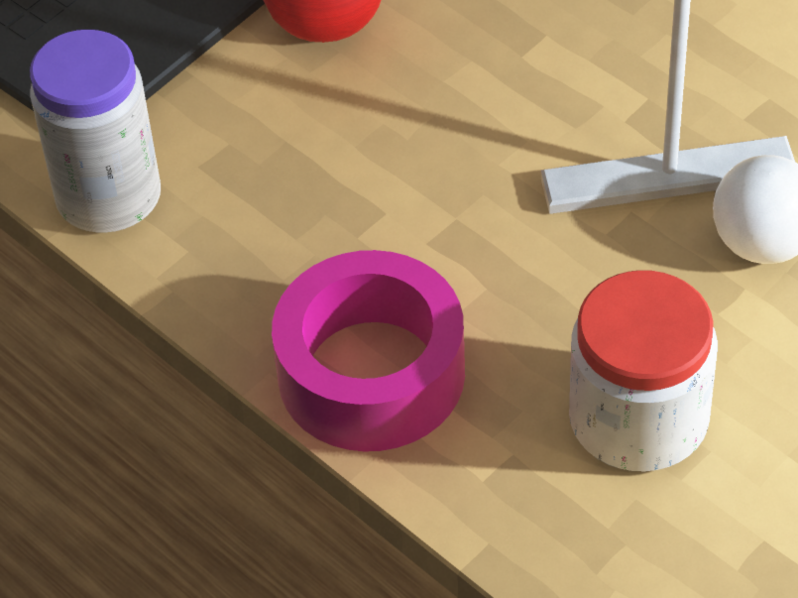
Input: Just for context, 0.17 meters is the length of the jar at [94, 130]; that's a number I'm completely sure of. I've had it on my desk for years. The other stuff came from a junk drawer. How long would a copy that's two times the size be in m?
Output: 0.34
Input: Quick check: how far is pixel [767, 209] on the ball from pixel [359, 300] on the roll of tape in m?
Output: 0.33
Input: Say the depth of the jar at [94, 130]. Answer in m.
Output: 1.83
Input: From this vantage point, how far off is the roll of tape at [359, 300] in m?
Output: 1.86
